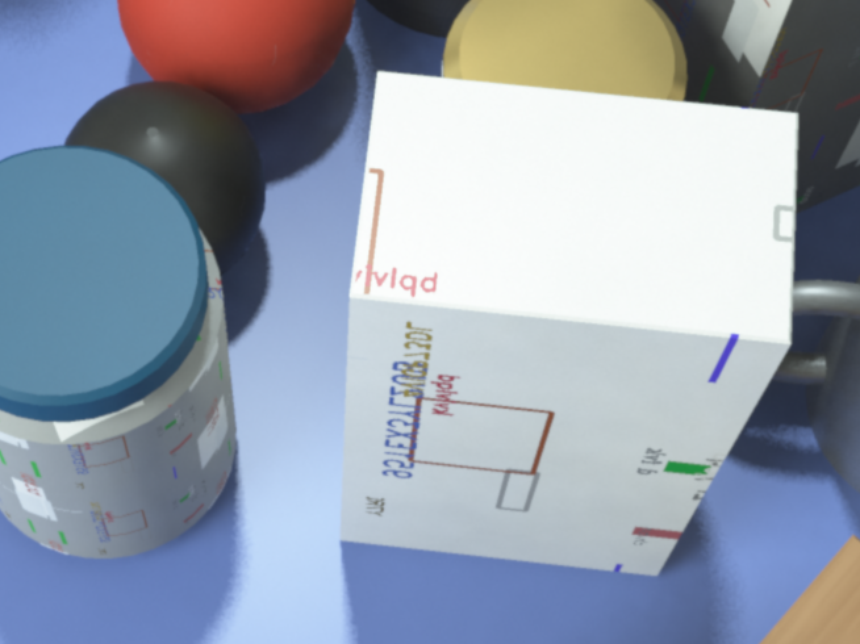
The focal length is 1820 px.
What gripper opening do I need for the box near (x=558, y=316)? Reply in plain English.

Somewhere near 9.9 cm.

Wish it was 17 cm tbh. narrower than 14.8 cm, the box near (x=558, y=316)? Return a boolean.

true

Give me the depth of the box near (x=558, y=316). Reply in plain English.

The depth is 41 cm.

